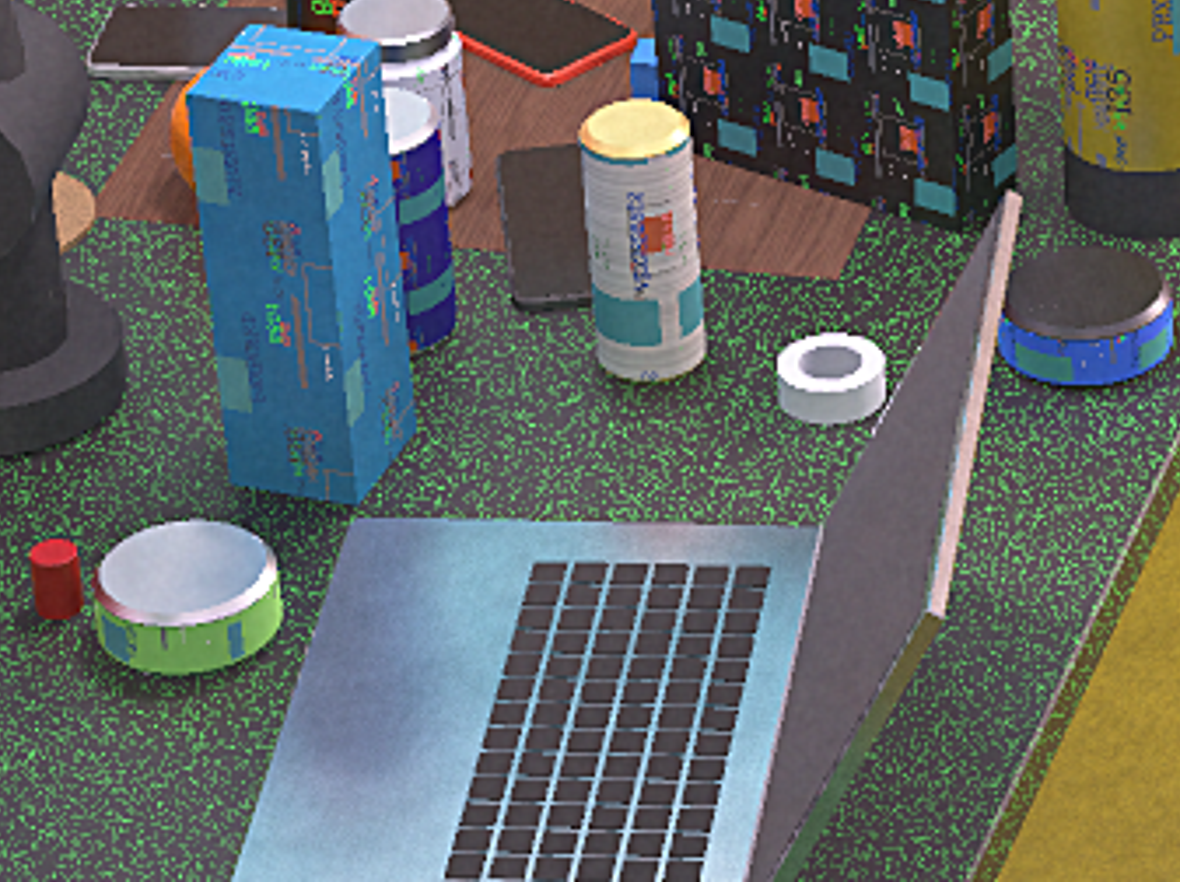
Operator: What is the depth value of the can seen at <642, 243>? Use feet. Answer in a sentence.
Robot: In camera coordinates, the can seen at <642, 243> has a depth of 10.3 ft.
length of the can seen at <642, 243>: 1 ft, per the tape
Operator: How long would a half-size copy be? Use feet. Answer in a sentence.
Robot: That would be 0.5 ft.
